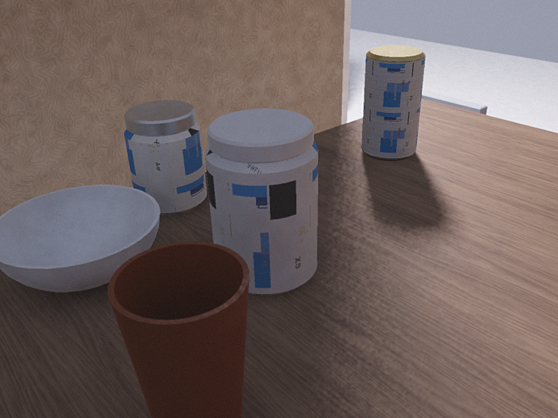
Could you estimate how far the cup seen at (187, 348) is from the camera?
25 centimetres
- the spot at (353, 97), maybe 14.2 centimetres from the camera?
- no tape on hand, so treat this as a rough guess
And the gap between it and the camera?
380.8 centimetres
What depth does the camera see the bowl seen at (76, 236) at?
49.3 centimetres
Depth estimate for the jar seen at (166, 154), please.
50.5 centimetres
